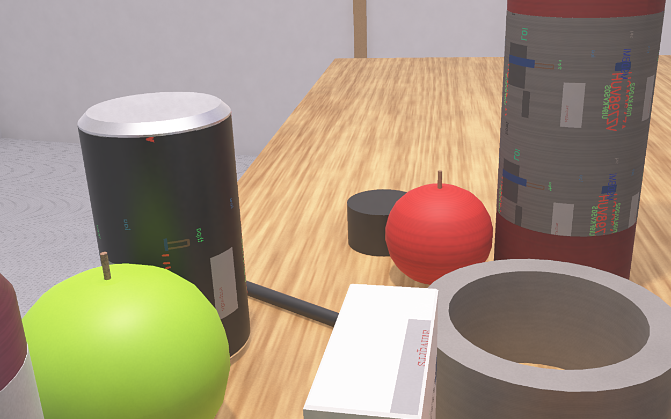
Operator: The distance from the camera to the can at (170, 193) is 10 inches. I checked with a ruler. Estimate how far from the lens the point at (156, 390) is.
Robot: Around 8.1 inches
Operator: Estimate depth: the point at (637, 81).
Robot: Around 11.6 inches
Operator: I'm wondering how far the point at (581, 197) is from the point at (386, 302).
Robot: Around 6 inches
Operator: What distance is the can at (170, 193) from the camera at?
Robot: 10 inches
